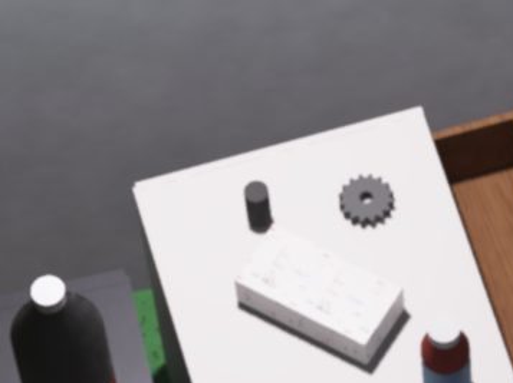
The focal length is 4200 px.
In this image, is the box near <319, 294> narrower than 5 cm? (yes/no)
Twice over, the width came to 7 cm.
No.
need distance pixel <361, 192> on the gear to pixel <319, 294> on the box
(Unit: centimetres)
12 cm.
